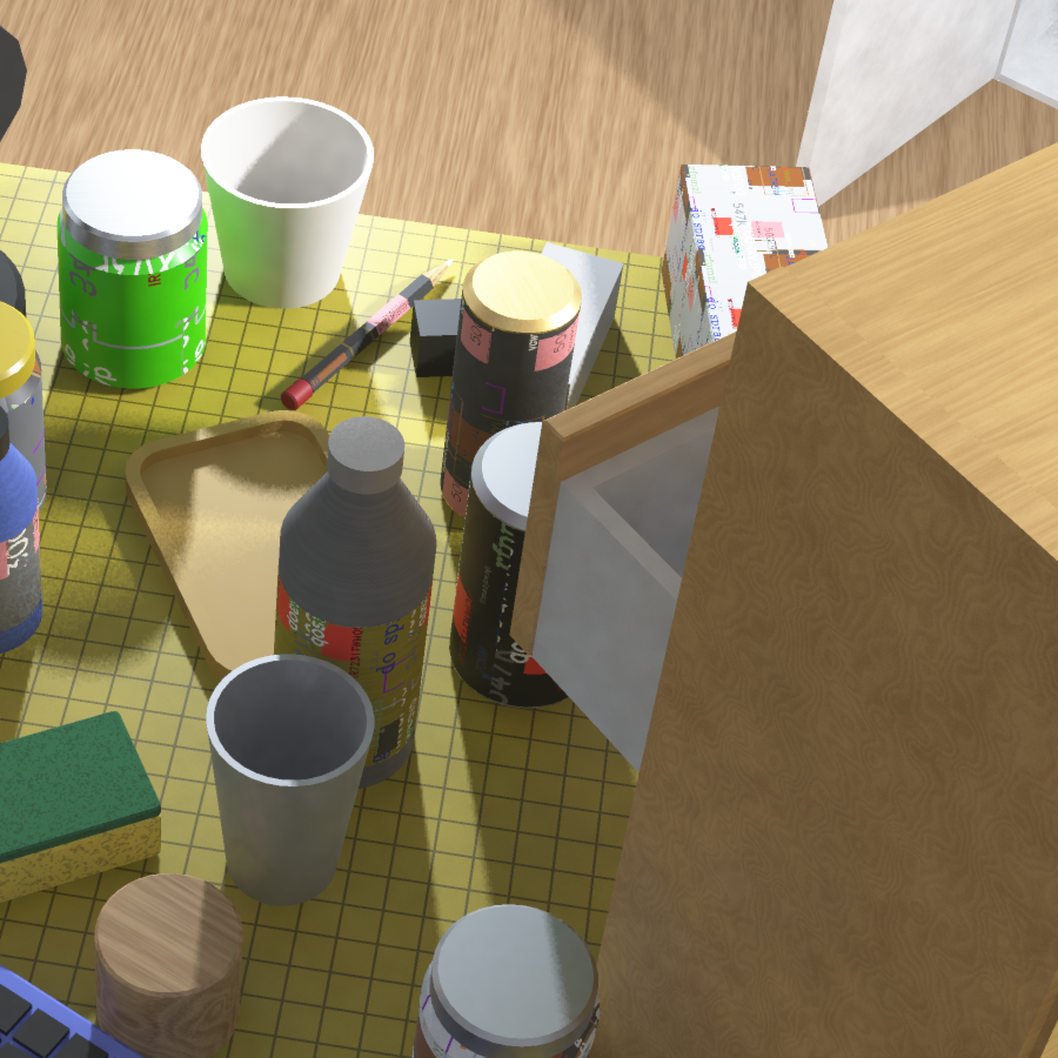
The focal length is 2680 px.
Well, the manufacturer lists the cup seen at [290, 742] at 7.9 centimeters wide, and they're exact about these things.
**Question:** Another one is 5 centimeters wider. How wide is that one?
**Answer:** Going by the figure you gave, it's 12.9 centimeters.

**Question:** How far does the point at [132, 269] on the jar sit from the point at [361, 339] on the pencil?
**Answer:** 18.3 centimeters

